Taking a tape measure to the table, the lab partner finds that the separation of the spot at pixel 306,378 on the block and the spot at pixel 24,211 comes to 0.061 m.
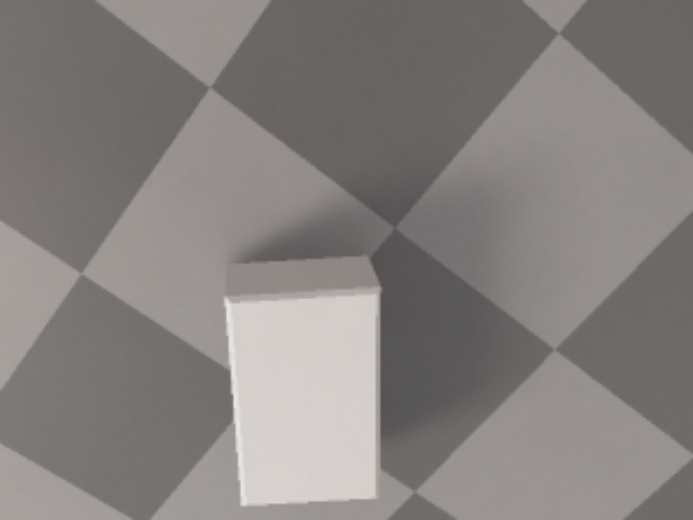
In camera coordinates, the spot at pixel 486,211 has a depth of 0.164 m.
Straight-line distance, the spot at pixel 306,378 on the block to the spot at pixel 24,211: 0.061 m.
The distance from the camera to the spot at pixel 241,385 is 0.15 m.
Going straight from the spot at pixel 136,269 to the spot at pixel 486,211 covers 0.067 m.
